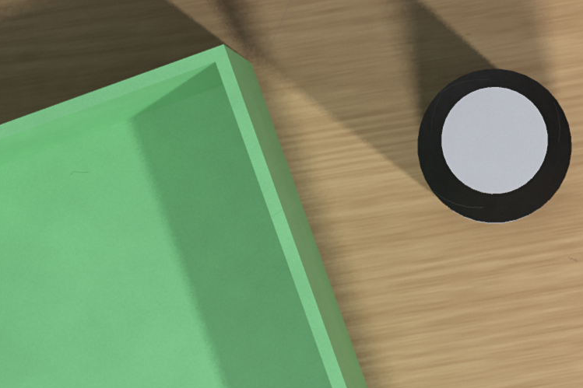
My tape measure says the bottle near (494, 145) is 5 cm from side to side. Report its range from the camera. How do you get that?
Actual size = 5.0 cm, as given
Edge pixels: (417, 146), (570, 146)
Apparent size = 570 - 417 = 153 px
Focal length ≈ 2120 px
Depth = focal length × actual size / apparent size = 2120 × 5.0 / 153 = 69.3 cm
